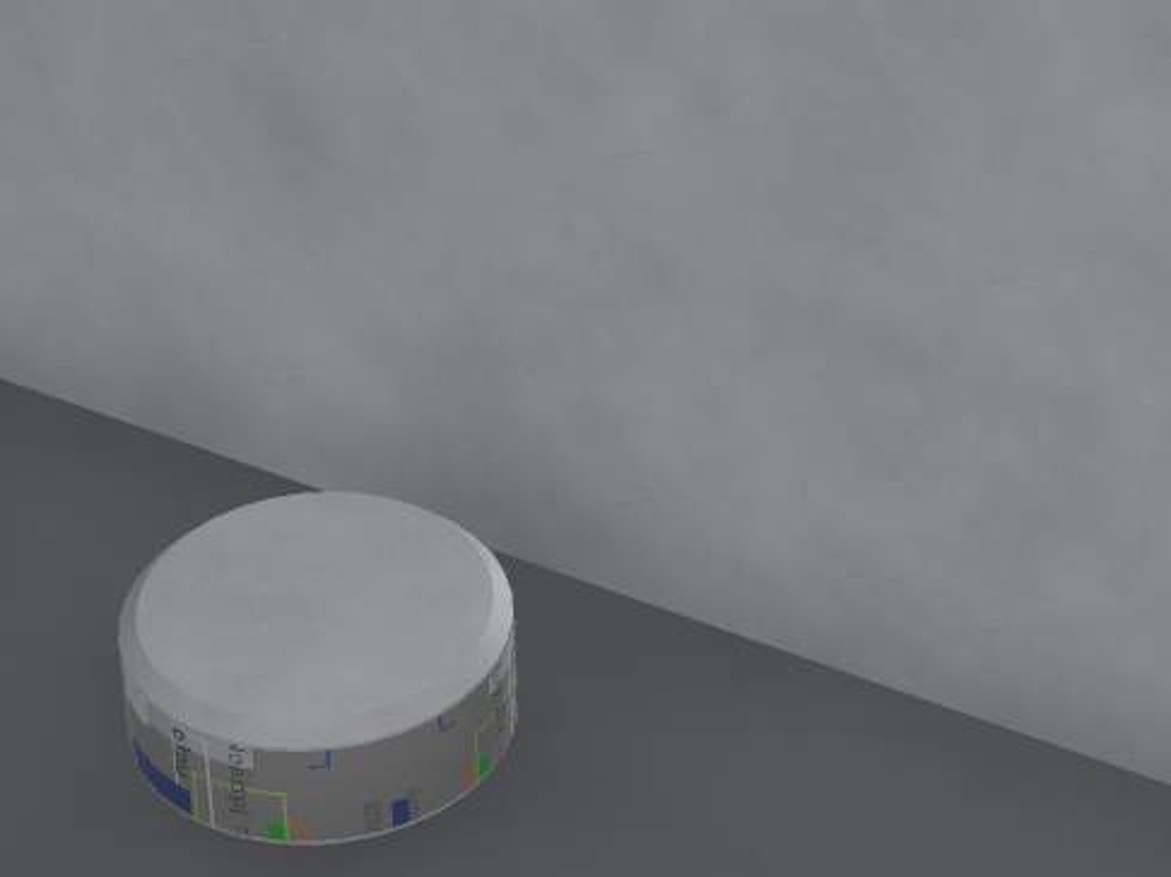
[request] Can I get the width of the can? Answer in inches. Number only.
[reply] 3.3
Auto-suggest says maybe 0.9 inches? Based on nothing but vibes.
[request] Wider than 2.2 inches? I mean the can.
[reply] yep
